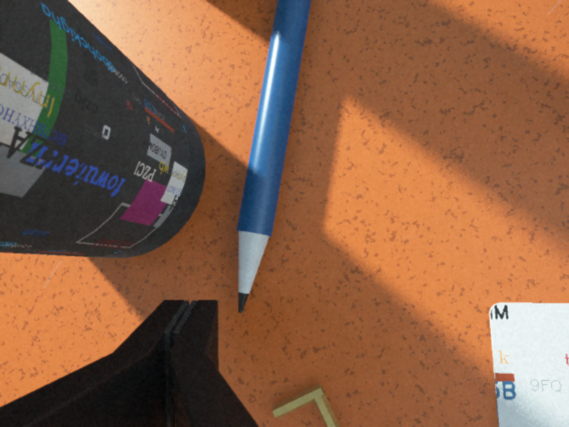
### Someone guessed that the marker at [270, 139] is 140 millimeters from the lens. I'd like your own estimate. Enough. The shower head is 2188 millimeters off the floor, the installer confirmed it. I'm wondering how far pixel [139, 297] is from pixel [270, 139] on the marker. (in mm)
70 millimeters.

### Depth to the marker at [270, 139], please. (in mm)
122 millimeters.

